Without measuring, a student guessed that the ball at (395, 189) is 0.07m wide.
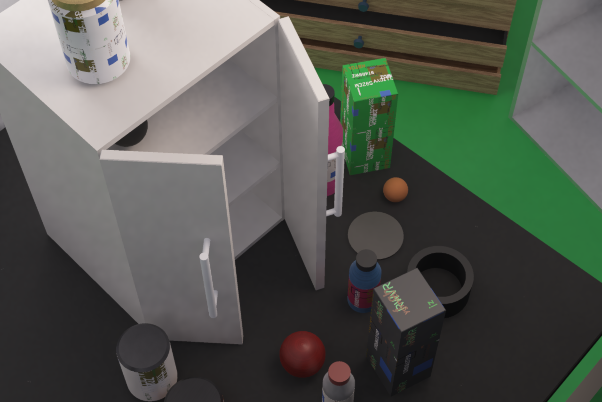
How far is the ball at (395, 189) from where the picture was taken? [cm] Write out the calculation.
Physical size ≈ 3.9 cm
Endpoints: (383, 189), (407, 189)
Apparent size = 407 − 383 = 24 px
Focal length ≈ 1070 px
Distance = focal length × physical size / apparent size = 1070 × 3.9 / 24 = 173.9 cm
